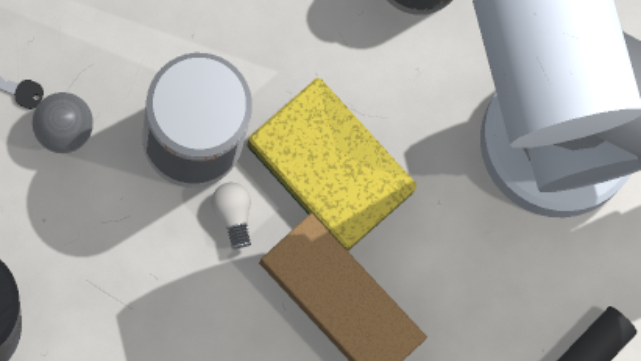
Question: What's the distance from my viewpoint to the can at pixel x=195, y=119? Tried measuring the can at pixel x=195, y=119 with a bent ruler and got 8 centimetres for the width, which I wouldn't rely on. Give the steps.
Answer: True size ≈ 6.4 cm
Opposite edges: (145, 107), (245, 132)
Apparent size = √((245 - 145)² + (132 - 107)²) = 103 px
Focal length ≈ 3310 px
Distance from the camera = focal length · true size / apparent size = 3310 · 6.4 / 103 = 205.7 cm
